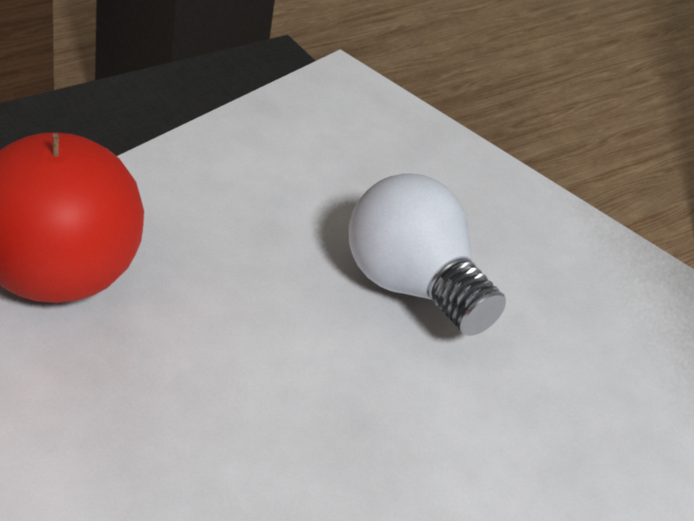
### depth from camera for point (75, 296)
About 494 mm

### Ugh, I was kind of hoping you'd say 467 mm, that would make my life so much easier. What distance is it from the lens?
About 494 mm

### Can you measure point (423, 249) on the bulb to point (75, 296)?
About 153 mm

